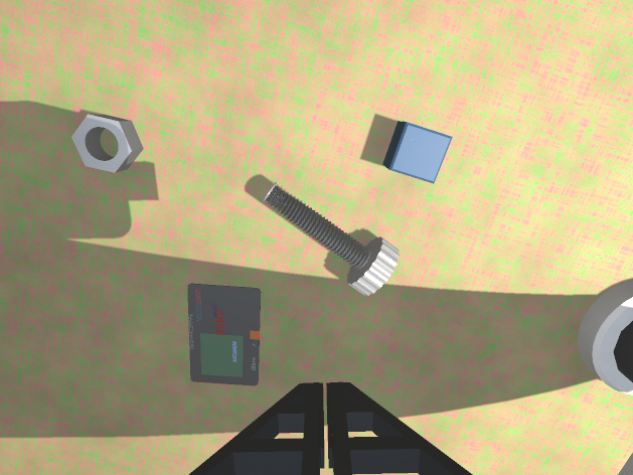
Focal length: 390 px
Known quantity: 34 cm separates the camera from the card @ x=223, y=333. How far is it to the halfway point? 17 cm
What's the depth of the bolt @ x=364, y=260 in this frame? 28.5 cm
